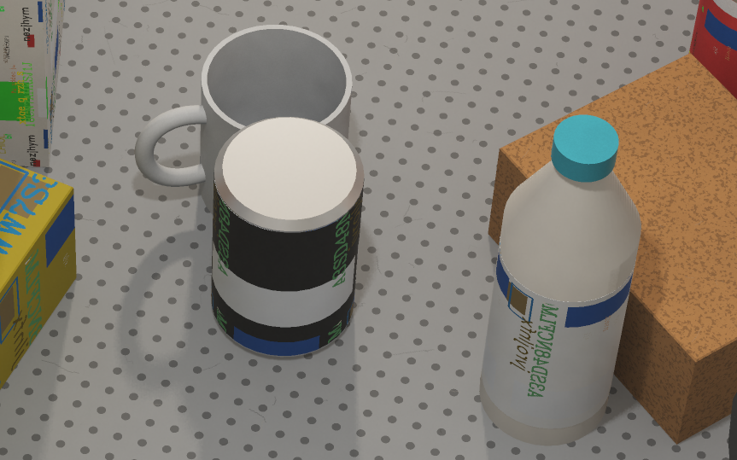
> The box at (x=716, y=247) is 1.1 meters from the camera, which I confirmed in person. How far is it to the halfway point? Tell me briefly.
Going by the figure you gave, it's 0.55 meters.
